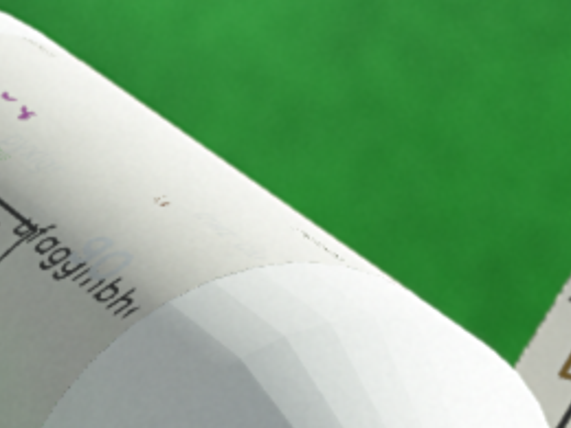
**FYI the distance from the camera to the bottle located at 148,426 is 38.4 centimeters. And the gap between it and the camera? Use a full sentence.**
The z-distance from the camera to the bottle located at 148,426 is 38.4 centimeters.

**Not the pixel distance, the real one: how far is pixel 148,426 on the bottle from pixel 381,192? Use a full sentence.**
The straight-line distance between pixel 148,426 on the bottle and pixel 381,192 is 20.8 centimeters.

